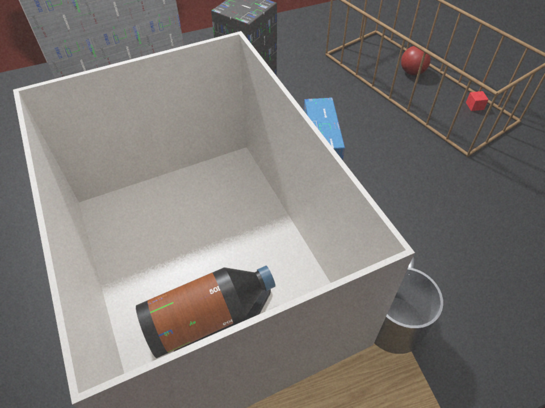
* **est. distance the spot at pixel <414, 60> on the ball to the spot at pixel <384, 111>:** 12.7 centimeters
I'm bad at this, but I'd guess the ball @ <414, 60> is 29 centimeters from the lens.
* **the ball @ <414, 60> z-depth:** 88.9 centimeters
